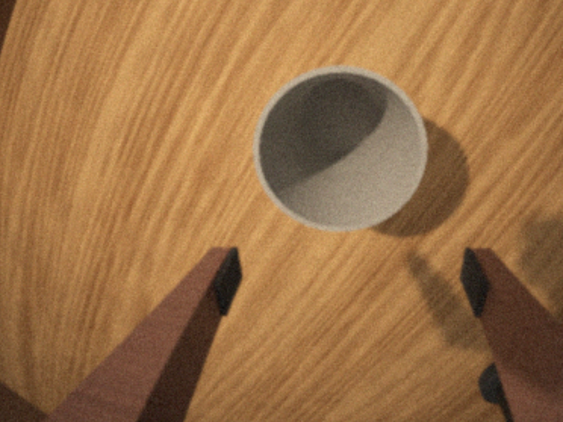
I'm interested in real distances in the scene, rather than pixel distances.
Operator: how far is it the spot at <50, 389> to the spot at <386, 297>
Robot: 60 cm
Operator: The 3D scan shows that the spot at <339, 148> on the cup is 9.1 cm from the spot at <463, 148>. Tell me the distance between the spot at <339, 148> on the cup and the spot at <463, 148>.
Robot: 9.1 cm
